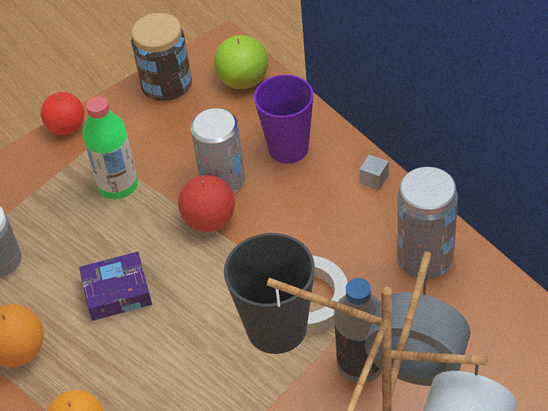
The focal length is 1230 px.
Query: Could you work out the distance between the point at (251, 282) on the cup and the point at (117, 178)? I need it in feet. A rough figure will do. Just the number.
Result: 2
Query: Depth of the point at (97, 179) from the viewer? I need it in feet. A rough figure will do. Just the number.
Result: 6
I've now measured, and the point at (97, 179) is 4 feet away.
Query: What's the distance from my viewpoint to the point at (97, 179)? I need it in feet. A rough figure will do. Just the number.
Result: 4
